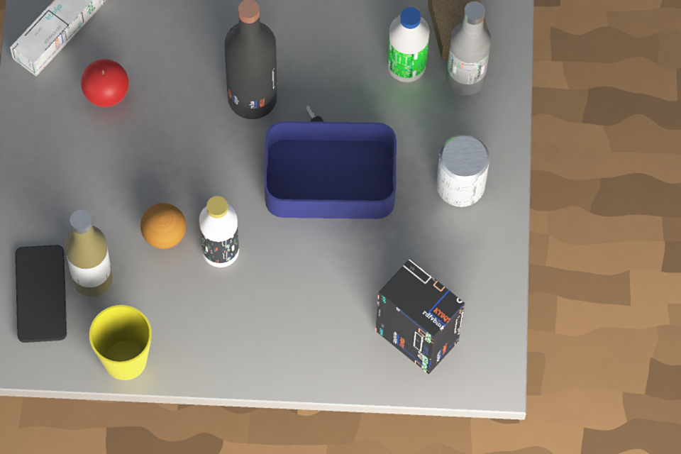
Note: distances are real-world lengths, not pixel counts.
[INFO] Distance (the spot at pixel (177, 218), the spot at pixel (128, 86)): 0.25 m.
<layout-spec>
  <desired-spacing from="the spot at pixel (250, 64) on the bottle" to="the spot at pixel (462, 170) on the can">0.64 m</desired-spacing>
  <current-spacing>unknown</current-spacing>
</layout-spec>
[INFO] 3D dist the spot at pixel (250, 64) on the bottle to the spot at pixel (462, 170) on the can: 0.35 m.
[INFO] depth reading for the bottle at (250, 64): 3.95 m.
